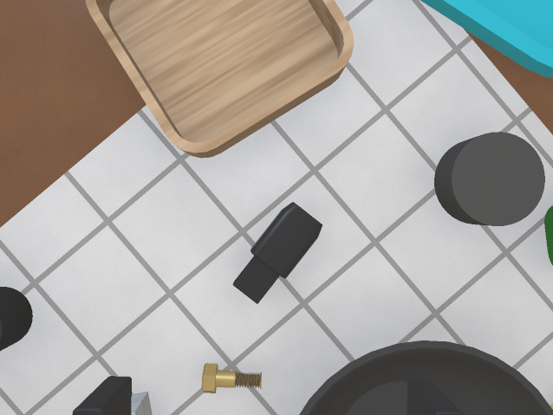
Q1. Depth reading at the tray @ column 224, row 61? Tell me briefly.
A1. I'd estimate 22.7 cm.

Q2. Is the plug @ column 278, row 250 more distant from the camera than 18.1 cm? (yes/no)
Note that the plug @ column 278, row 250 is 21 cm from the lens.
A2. yes

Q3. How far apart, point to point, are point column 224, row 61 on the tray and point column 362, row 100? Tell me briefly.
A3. 7.1 cm

